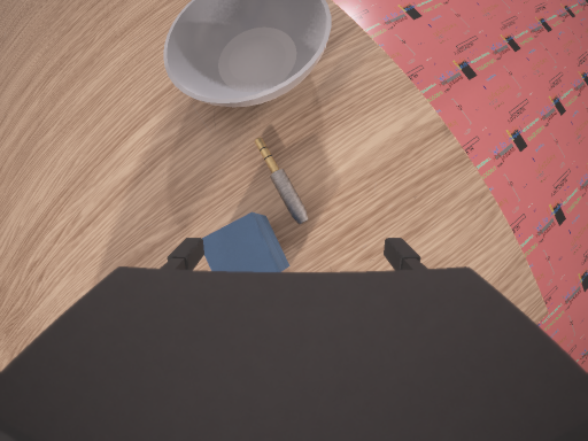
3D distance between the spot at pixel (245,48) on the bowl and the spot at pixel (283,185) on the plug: 125 millimetres
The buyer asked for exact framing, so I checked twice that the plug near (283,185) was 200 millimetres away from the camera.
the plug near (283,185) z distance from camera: 200 millimetres
